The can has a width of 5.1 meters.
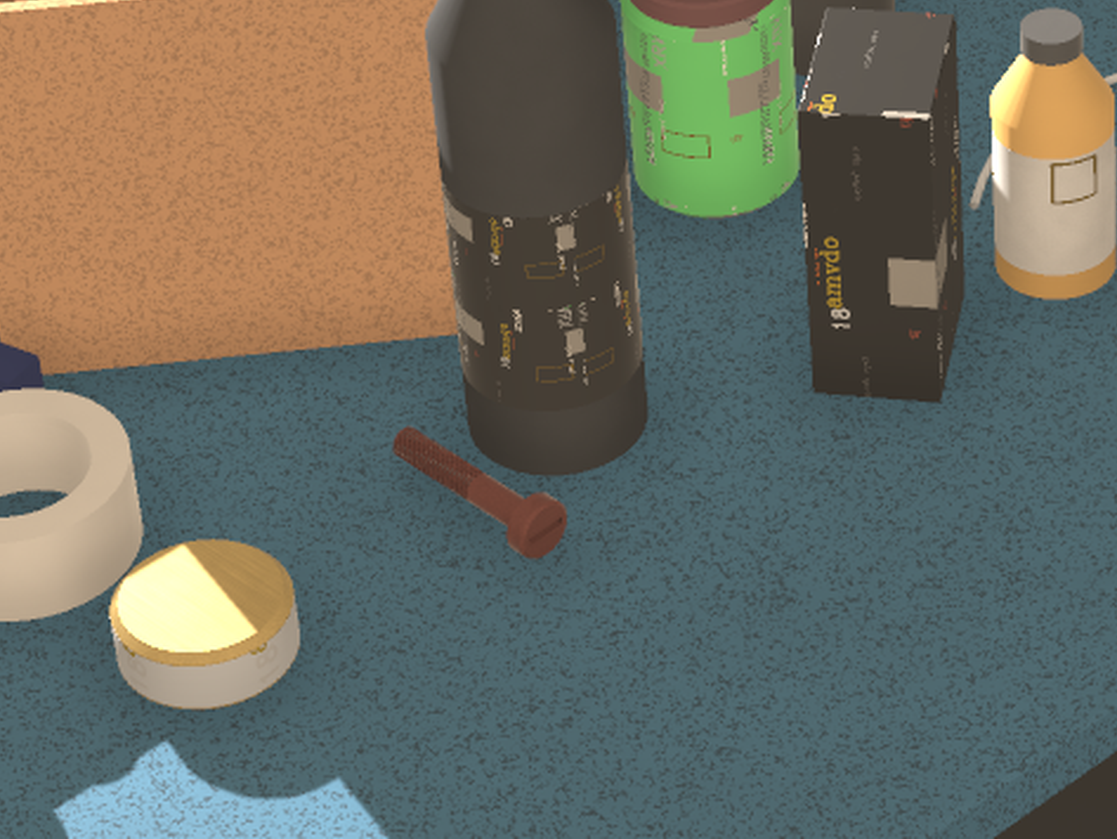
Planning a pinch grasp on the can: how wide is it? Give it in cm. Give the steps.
5.1 meters can't be right, so I'll go by the picture.
Depth ≈ 211.3 cm
Edges: (115, 637), (295, 611)
Apparent size = √((295 − 115)² + (637 − 611)²) = 182 px
Focal length ≈ 4650 px
True size = depth × apparent size ÷ focal length = 211.3 × 182 ÷ 4650 = 8.3 cm
